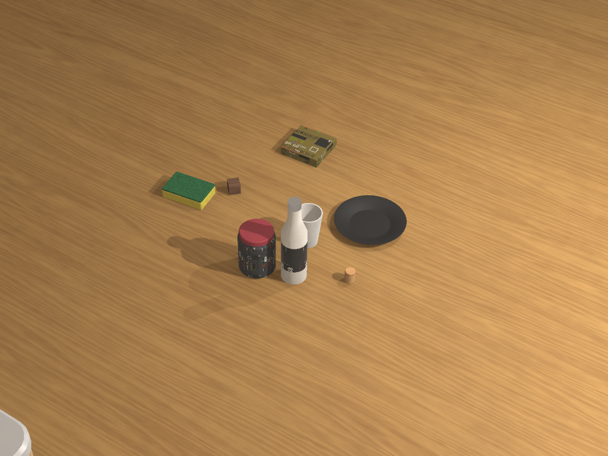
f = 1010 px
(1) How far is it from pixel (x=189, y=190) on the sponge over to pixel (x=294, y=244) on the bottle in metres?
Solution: 0.4m
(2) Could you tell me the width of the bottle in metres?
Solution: 0.06m
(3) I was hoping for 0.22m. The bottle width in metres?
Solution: 0.06m
